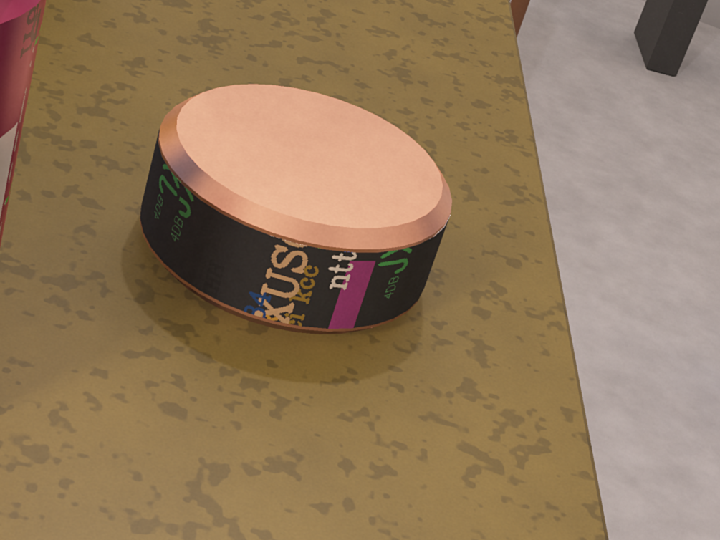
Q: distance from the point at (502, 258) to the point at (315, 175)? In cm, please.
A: Around 8.8 centimetres.
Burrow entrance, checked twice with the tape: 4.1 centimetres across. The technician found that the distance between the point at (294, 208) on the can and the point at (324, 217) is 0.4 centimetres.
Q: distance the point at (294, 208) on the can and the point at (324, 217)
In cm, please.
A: I get 0.4 centimetres.
